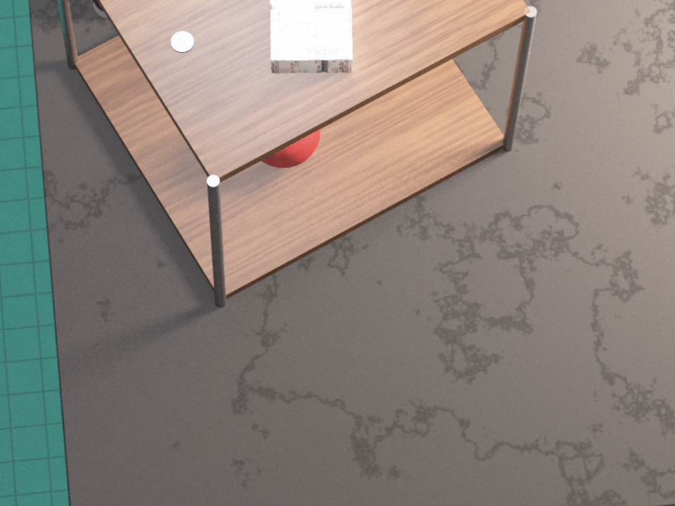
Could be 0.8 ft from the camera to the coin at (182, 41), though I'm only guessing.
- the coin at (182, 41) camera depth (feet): 8.8
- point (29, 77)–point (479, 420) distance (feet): 4.3
